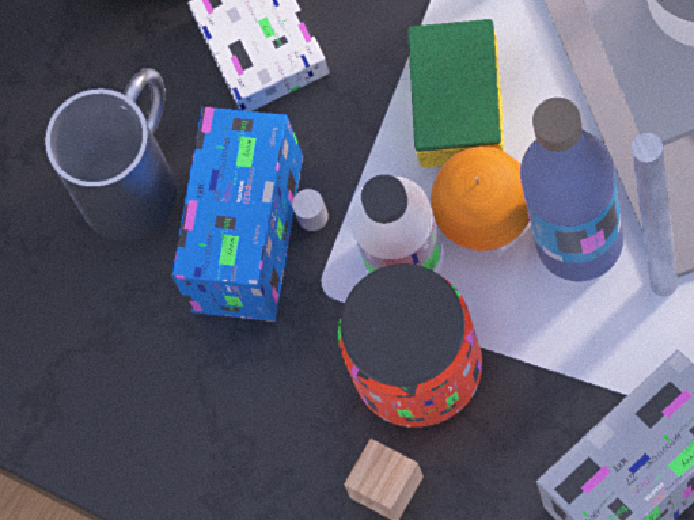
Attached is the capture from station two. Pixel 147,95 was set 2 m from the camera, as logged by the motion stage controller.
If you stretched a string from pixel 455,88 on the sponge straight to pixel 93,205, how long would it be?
0.2 m

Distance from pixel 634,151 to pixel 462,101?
0.2 m

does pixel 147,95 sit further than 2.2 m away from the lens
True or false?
false

